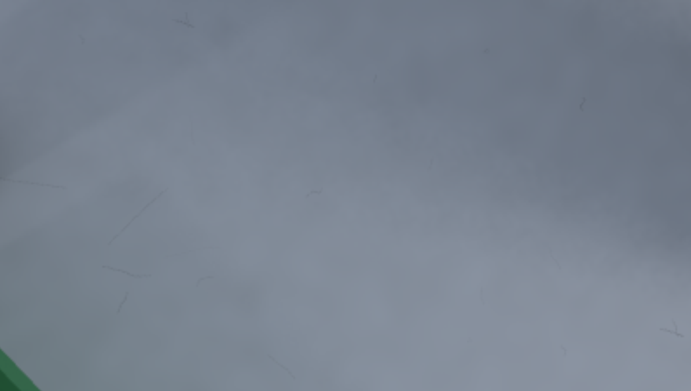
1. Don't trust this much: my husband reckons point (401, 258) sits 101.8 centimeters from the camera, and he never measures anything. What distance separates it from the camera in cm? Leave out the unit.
119.9
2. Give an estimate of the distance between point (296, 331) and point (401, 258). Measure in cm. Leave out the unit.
5
